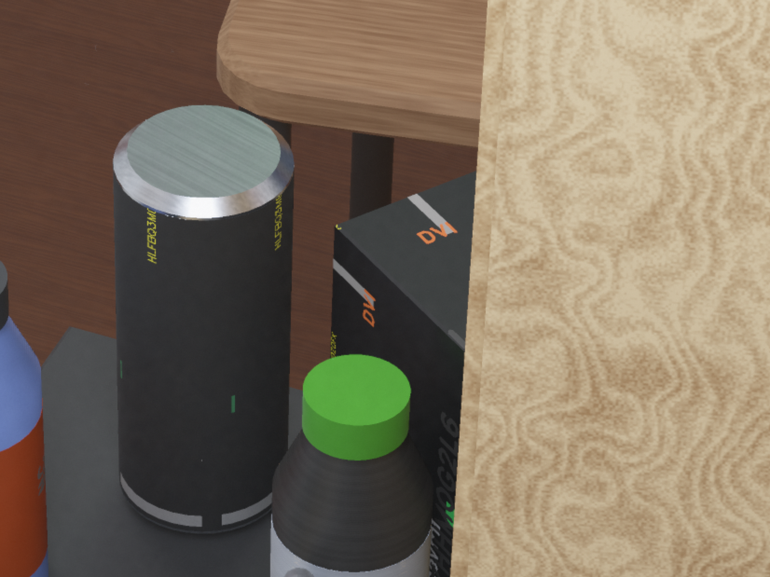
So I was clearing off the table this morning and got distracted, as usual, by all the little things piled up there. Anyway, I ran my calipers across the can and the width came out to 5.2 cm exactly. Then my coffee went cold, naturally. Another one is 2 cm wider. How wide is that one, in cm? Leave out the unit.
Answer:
7.2
